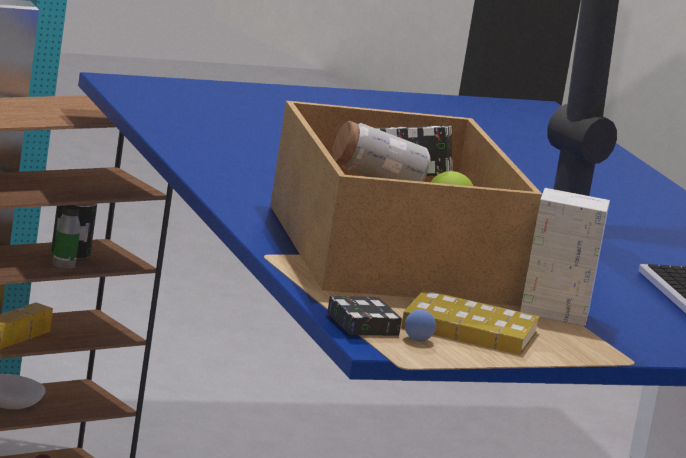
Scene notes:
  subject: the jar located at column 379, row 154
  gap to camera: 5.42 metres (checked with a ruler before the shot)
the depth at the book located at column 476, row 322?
5.11 metres
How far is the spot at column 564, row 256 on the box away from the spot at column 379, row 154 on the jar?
0.44 metres
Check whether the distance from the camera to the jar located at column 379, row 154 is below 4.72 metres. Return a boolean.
False
